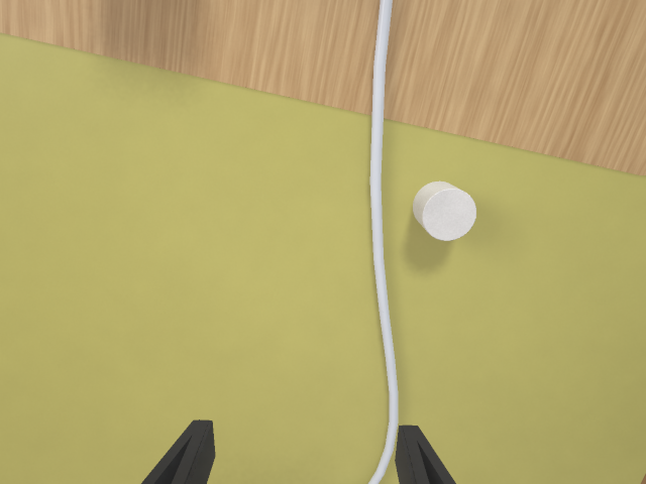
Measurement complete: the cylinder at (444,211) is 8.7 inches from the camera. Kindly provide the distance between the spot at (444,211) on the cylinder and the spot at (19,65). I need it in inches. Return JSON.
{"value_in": 10.1}
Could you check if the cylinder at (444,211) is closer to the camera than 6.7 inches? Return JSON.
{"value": false}
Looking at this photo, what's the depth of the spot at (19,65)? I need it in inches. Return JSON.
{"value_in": 8.7}
